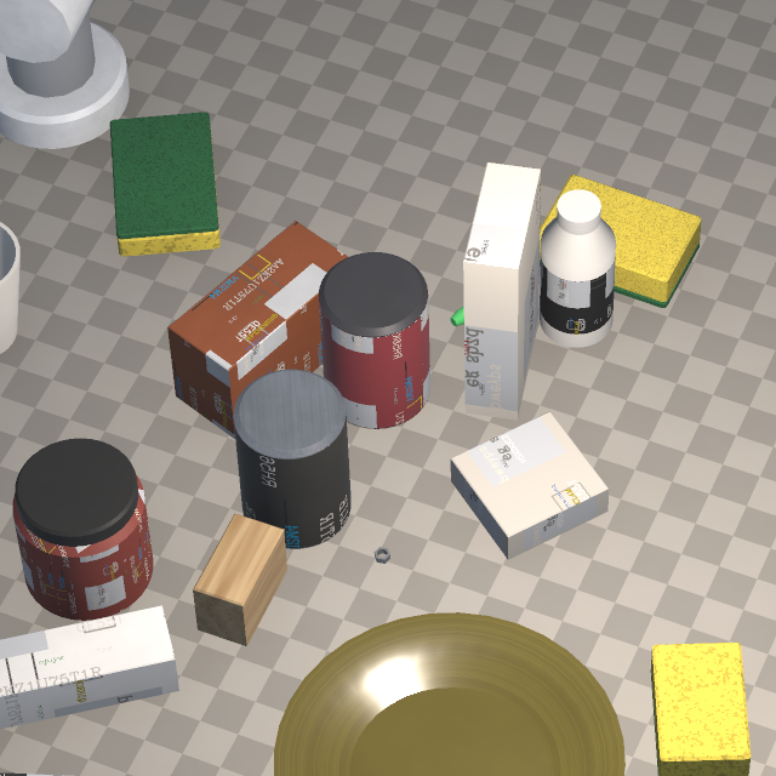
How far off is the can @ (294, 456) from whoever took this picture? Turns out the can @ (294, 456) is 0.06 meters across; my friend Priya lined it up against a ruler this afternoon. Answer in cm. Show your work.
Actual span ~ 6.0 cm (from the question)
Edges: (237, 462), (349, 456)
Span in pixels = sqrt((349 - 237)**2 + (462 - 456)**2) = 112 px
Focal length ~ 3540 px
Depth = focal length * actual span / span in pixels = 3540 * 6.0 / 112 = 189.6 cm
